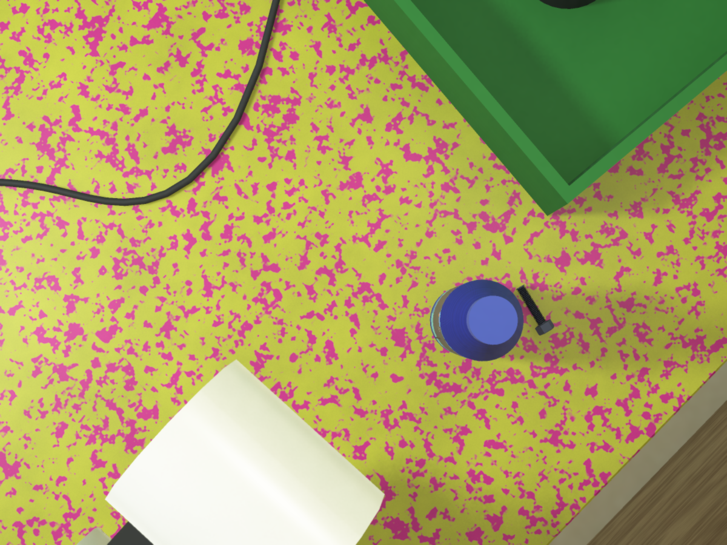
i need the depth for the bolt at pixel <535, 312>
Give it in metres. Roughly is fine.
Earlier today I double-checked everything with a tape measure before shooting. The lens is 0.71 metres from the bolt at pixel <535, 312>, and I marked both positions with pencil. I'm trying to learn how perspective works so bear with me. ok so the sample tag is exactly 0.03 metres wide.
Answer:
0.71 metres
